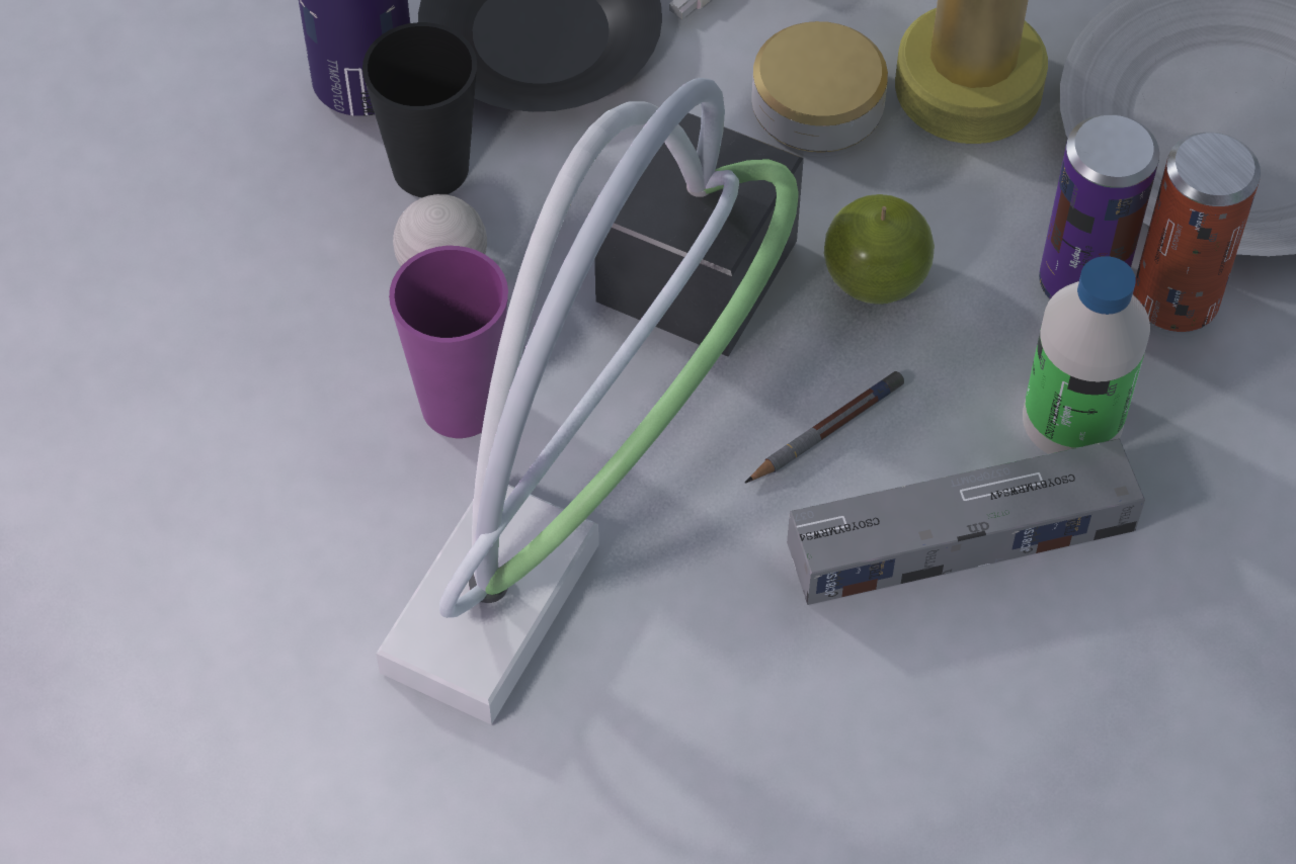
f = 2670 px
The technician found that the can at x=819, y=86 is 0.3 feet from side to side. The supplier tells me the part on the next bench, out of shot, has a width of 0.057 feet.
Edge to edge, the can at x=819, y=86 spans 0.3 feet.
